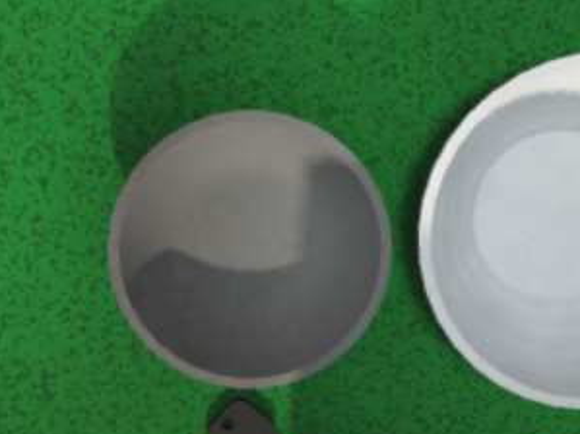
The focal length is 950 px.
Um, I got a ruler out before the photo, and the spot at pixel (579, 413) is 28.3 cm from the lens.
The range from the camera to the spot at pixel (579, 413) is 28.3 cm.
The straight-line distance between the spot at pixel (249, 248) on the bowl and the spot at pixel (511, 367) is 7.7 cm.
